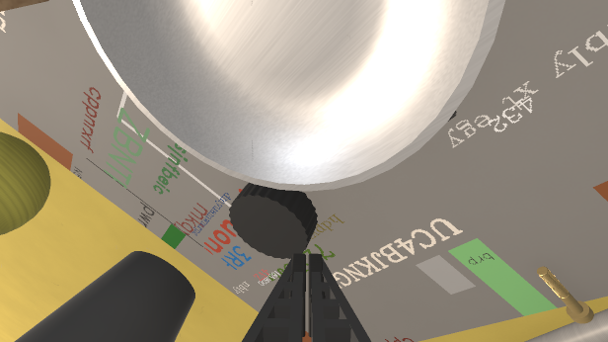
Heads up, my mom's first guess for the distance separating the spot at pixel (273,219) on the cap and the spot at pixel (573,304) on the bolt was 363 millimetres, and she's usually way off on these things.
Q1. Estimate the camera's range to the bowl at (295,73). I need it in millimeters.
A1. The distance from the camera to the bowl at (295,73) is 114 millimetres.

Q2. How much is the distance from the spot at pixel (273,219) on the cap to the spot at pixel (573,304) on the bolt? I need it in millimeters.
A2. The segment joining the spot at pixel (273,219) on the cap and the spot at pixel (573,304) on the bolt has a length of 119 millimetres.

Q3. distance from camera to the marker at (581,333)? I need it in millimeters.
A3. The range from the camera to the marker at (581,333) is 130 millimetres.

